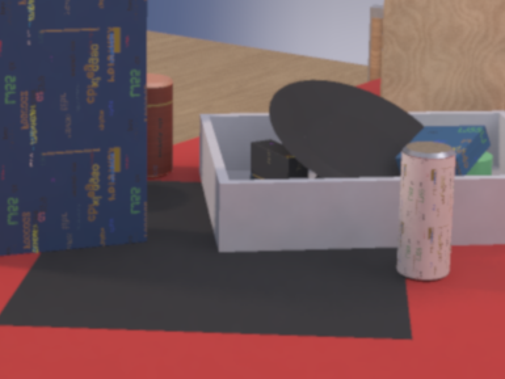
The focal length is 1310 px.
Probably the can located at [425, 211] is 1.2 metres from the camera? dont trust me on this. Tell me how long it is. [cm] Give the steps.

Depth: about 130.2 cm
Edges: (423, 281), (429, 142)
Size in the image = sqrt((429 - 423)^2 + (281 - 142)^2) = 139 px
Real size = depth * size in the image / focal length = 130.2 * 139 / 1310 = 13.8 cm
